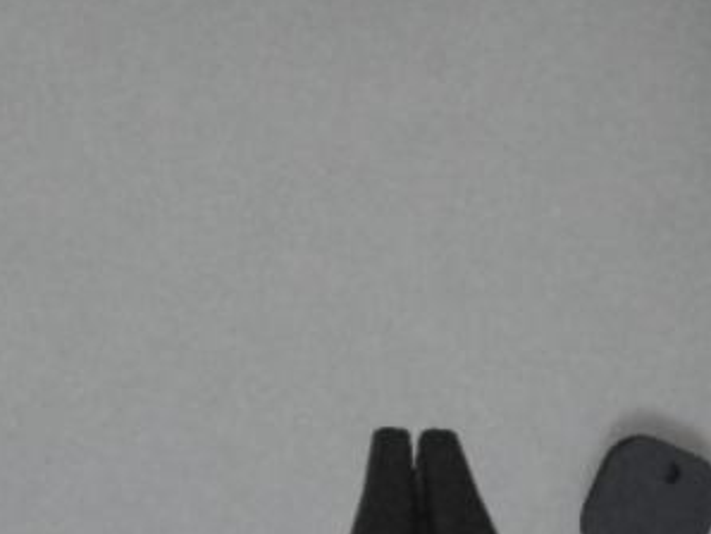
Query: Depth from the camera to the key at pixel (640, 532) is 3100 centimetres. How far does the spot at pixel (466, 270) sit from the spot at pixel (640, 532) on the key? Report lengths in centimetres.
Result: I get 6.2 centimetres.
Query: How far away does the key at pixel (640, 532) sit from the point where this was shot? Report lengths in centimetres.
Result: I think there's been a mix-up: it looks like 22.5 centimetres, not 3100 centimetres.
